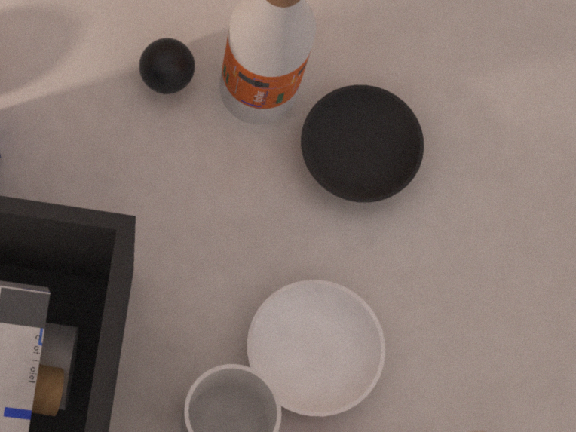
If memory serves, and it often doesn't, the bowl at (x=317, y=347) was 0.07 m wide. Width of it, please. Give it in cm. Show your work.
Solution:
Depth ≈ 131.6 cm
Edge pixels: (271, 383), (368, 306)
Size in pixels = √((368 - 271)² + (383 - 306)²) = 124 px
Focal length ≈ 1790 px
Real size = depth · size in pixels / focal length = 131.6 · 124 / 1790 = 9.1 cm
